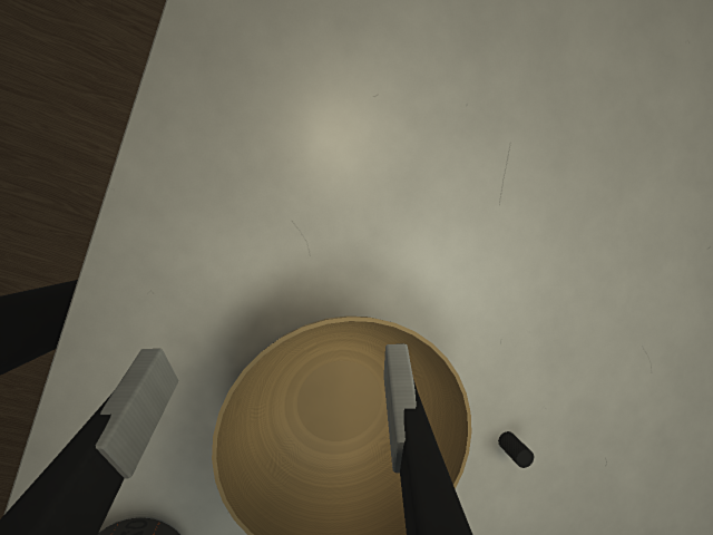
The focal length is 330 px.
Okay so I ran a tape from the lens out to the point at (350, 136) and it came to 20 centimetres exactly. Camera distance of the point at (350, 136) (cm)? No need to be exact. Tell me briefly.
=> Depth: 20 centimetres.
